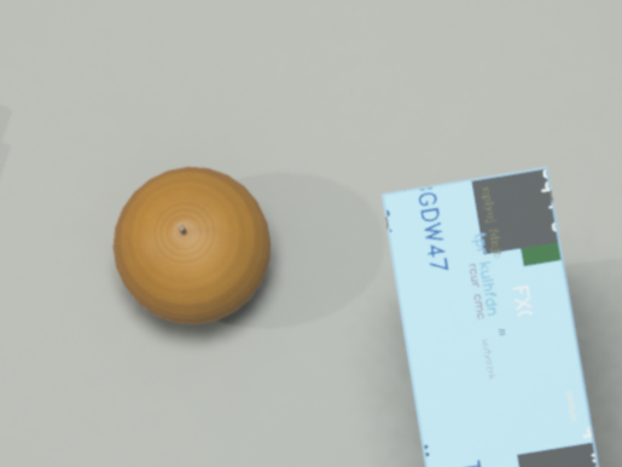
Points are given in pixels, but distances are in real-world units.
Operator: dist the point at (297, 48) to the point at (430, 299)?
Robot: That's roughly 24.8 centimeters.
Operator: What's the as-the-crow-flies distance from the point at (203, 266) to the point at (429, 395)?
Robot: 18.3 centimeters
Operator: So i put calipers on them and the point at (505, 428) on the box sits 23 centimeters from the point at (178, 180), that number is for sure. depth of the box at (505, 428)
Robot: That's 100.6 centimeters.
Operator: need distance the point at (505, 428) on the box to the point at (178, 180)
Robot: It comes to 23 centimeters.
